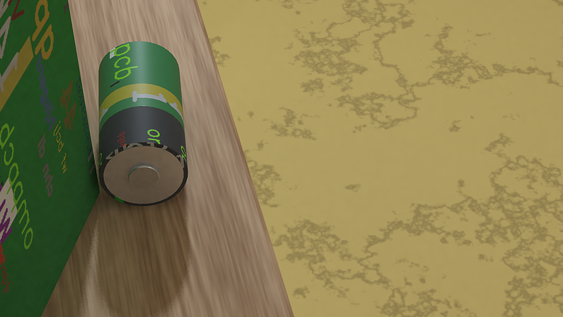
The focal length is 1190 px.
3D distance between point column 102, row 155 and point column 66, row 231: 31 mm.
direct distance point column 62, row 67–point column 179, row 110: 69 mm.
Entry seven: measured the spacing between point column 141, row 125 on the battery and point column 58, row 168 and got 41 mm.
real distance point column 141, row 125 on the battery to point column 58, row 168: 41 mm.
